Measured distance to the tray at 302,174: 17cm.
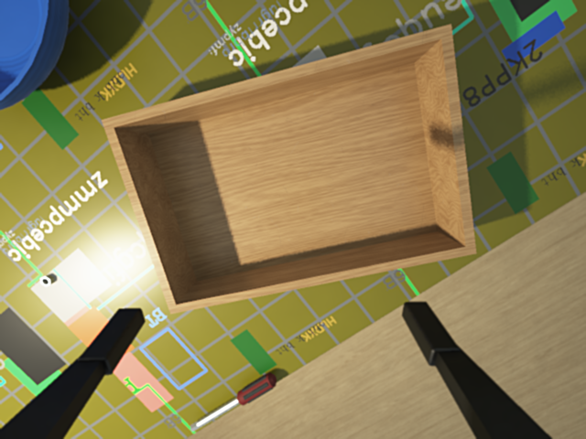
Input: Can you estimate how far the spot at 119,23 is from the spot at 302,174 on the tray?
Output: about 13.7cm
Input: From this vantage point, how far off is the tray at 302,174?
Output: 17cm
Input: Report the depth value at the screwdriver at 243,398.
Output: about 19.8cm
